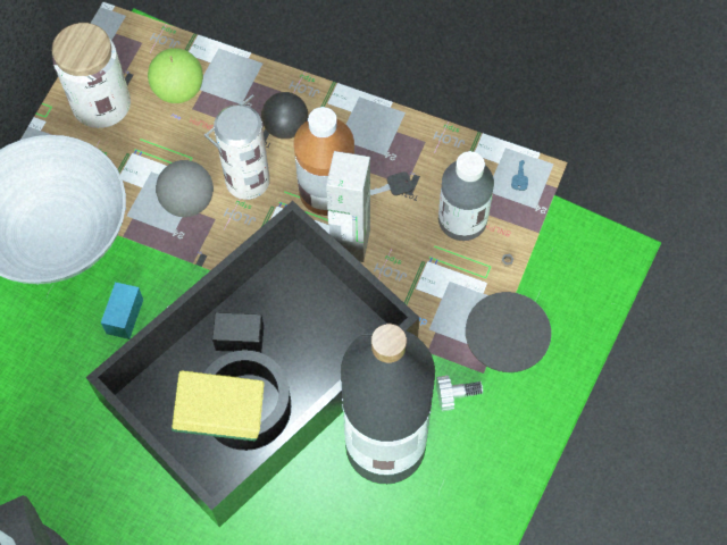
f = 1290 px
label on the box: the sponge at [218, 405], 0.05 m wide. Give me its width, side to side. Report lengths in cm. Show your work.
Physical size = 5.0 cm, as given
Answer: 5.0 cm
